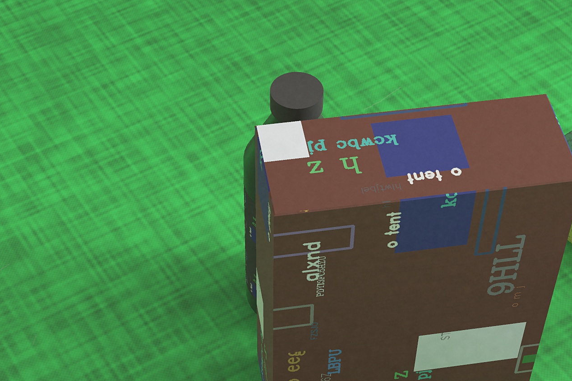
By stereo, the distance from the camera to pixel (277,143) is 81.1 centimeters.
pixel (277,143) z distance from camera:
81.1 centimeters.
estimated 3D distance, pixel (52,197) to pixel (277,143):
36.7 centimeters.
